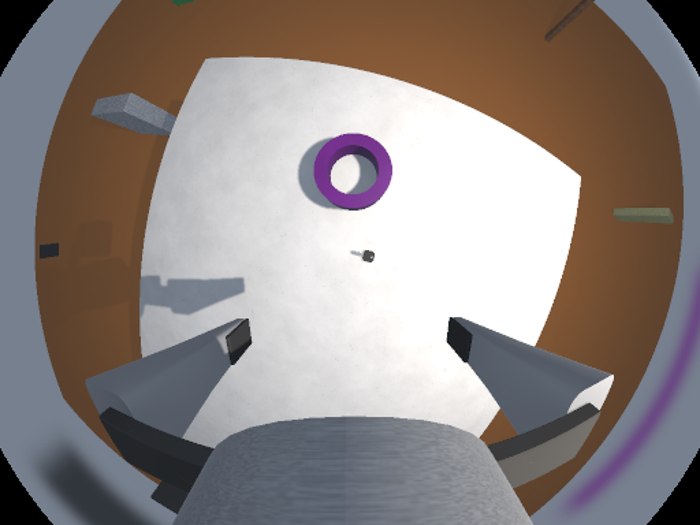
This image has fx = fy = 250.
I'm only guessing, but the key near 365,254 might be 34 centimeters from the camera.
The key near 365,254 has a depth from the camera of 40.1 centimeters.
